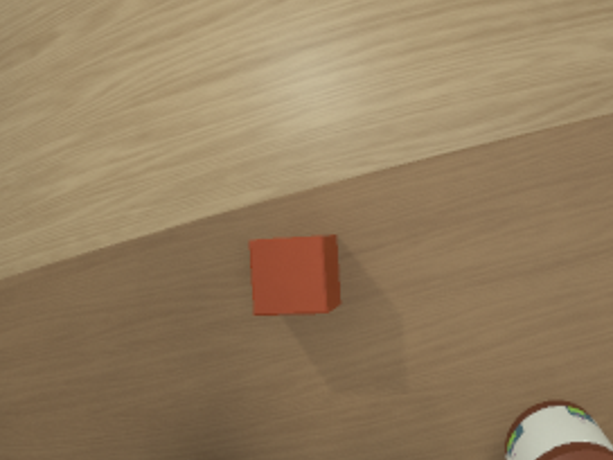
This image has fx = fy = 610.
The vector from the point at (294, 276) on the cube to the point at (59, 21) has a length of 108 centimetres.
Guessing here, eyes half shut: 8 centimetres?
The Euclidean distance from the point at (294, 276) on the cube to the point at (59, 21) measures 108 centimetres.
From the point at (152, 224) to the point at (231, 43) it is 36 centimetres.
